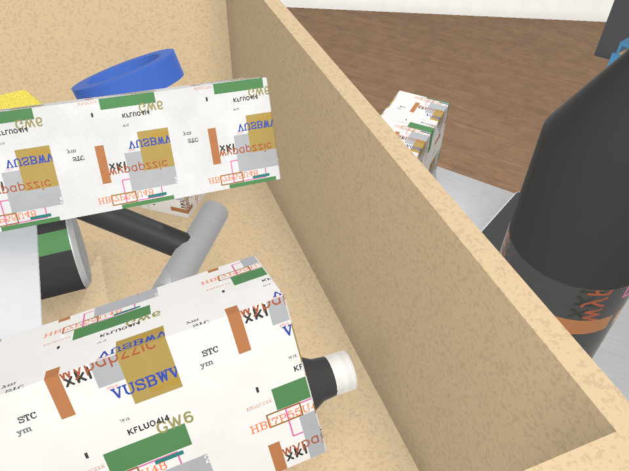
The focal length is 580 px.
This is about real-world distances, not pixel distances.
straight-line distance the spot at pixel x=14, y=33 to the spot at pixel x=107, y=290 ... 28 cm
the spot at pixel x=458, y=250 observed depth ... 29 cm
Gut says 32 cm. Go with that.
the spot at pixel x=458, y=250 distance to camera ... 29 cm
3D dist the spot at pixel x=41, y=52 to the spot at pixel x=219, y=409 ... 48 cm
